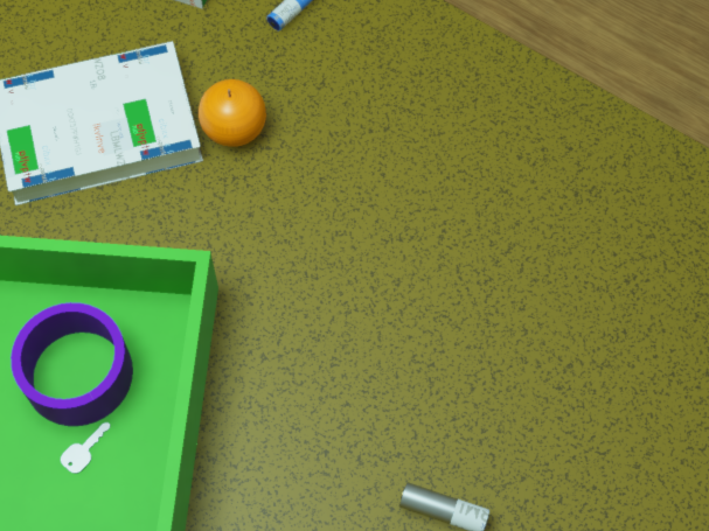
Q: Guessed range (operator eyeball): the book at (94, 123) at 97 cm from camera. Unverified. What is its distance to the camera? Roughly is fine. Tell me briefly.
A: Measured from the camera, the book at (94, 123) is 115 cm away.
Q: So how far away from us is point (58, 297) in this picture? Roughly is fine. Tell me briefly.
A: Point (58, 297) is at a depth of 111 cm.
